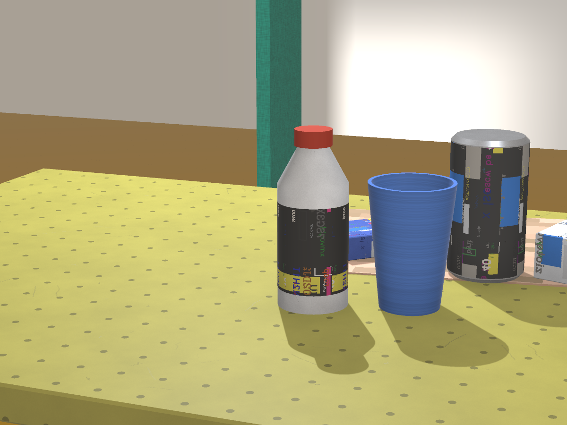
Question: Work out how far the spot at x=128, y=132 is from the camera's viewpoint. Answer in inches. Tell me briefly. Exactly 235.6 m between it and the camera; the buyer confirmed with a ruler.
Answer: Roughly 235.6 in. The 235.6 m figure must have the wrong number or unit.

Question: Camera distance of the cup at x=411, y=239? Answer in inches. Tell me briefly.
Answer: Close to 35.6 in.

